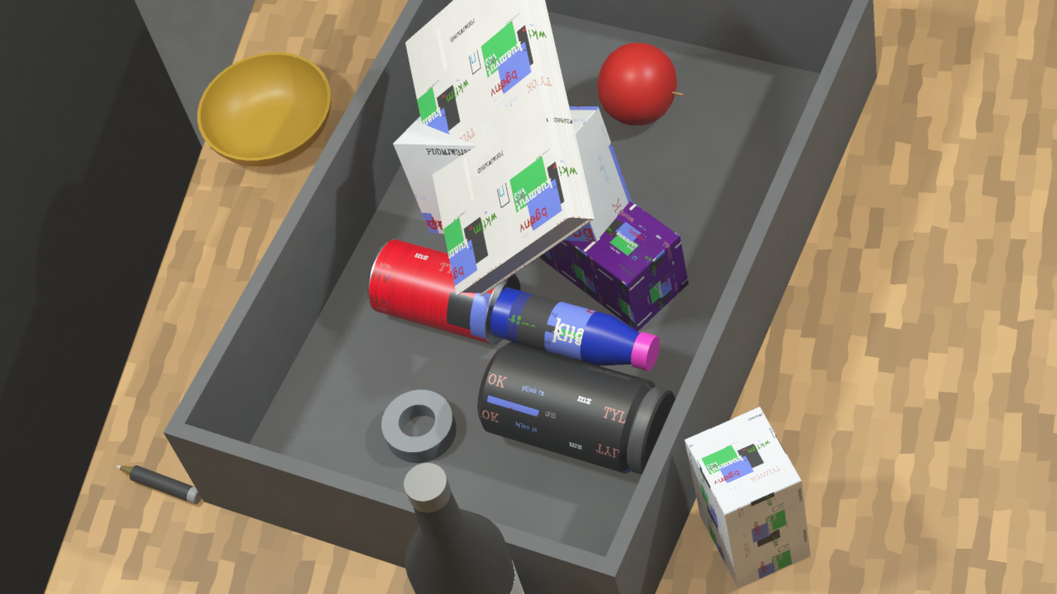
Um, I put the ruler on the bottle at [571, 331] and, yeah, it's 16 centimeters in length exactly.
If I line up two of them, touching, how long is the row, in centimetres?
32

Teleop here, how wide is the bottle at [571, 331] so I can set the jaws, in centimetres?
5

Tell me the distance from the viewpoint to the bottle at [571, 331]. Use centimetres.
206

